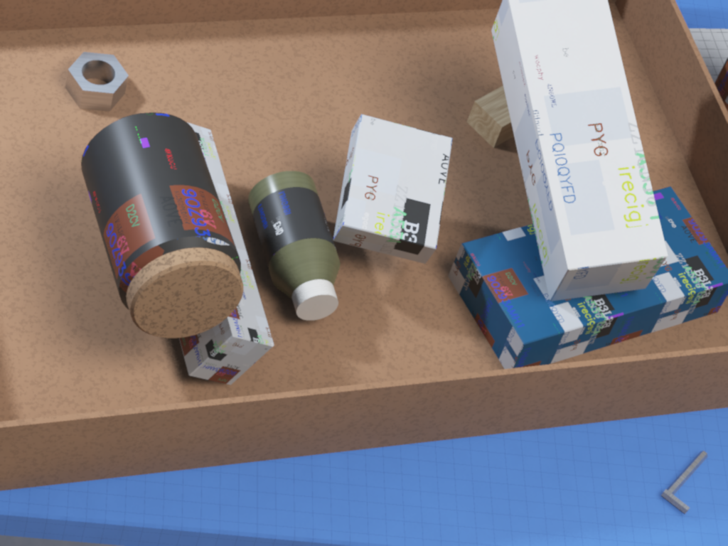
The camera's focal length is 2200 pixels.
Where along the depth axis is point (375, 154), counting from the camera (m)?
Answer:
It's 1.55 m away.
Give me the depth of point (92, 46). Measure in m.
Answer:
It's 1.66 m away.
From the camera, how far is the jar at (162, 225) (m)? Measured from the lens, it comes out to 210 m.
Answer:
I think there's been a mix-up: it looks like 1.4 m, not 210 m.
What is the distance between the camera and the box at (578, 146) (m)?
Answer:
The camera is 1.52 m from the box at (578, 146).
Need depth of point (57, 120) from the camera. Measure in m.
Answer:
1.6 m or so.
